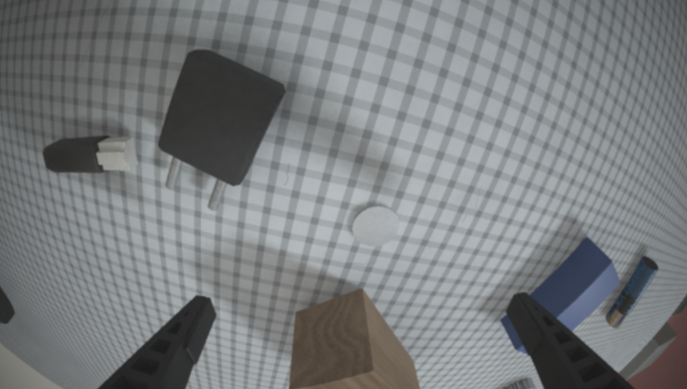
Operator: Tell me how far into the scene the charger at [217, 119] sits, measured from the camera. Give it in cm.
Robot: 8.1 cm
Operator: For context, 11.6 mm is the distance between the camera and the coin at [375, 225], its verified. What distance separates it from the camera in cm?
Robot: Roughly 11.6 cm. The 11.6 mm figure must have the wrong number or unit.
